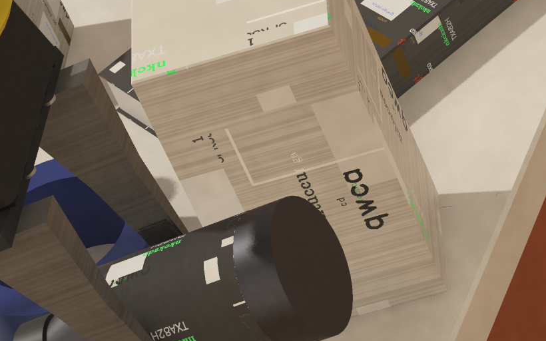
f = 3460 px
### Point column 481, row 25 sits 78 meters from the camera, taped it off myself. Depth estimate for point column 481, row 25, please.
Roughly 1.753 meters. The 78 meters figure must have the wrong number or unit.

